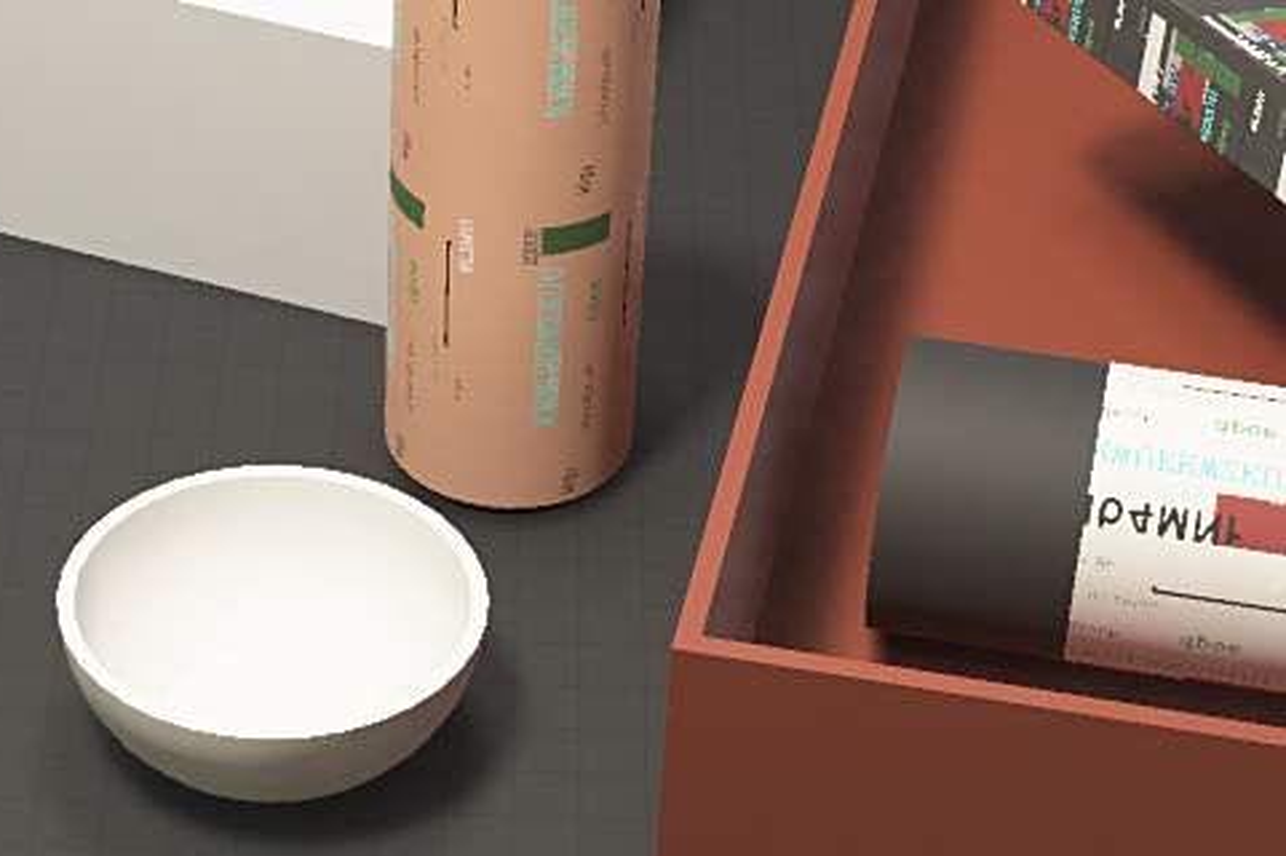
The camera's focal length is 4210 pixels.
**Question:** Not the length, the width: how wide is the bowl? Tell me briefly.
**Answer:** The bowl measures 0.08 m across.

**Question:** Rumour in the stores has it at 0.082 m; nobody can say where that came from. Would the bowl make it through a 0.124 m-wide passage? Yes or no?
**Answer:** Yes.

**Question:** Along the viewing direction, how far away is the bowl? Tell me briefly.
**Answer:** The depth of the bowl is 0.852 m.

